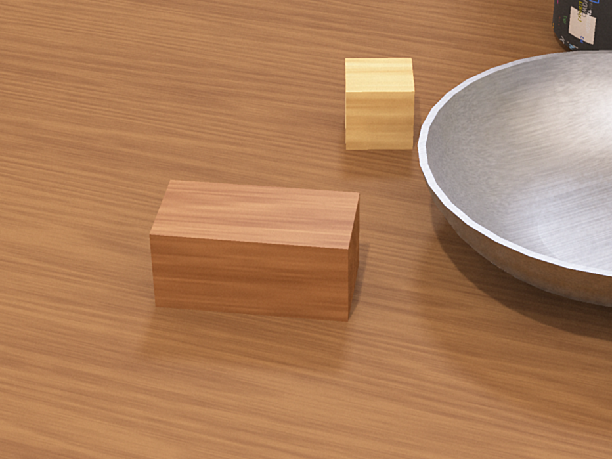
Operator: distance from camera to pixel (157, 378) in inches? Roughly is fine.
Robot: 23 in.
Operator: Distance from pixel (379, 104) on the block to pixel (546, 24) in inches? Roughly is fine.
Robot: 6 in.
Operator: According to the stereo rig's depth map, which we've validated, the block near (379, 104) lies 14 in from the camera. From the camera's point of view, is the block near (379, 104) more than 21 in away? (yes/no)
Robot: No.
